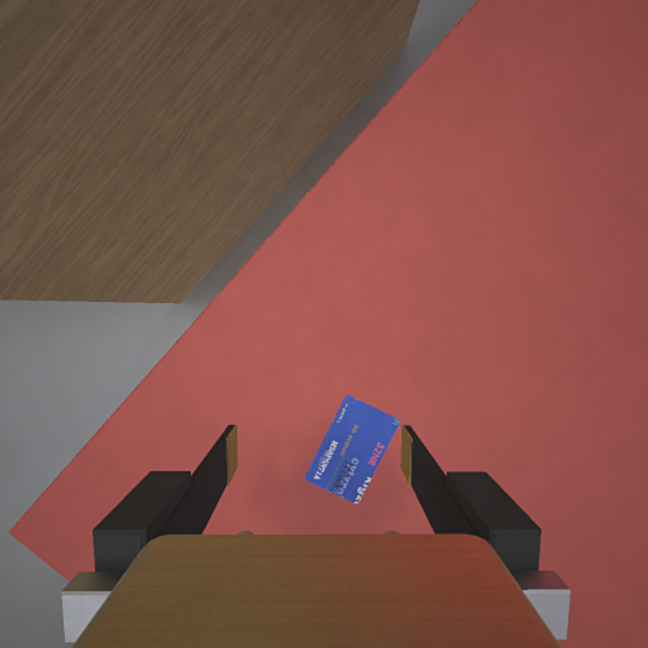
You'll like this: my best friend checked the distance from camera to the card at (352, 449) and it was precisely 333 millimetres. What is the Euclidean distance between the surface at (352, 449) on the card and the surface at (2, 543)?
2253 millimetres

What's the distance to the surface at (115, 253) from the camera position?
806 millimetres

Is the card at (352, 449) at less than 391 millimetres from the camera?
yes

